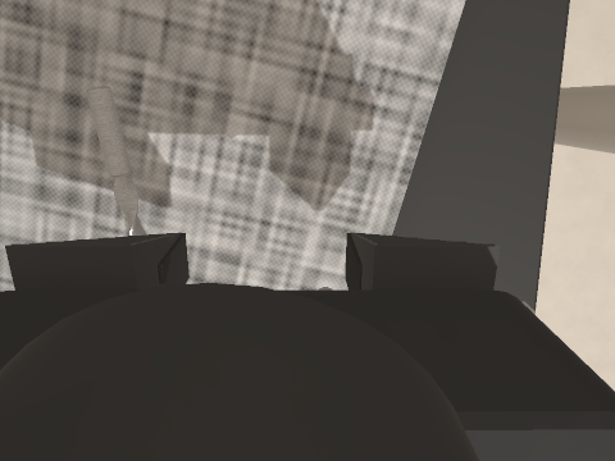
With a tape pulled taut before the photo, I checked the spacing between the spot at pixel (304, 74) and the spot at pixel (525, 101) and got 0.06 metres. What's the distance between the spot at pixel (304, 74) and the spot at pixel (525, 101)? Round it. 0.06 metres
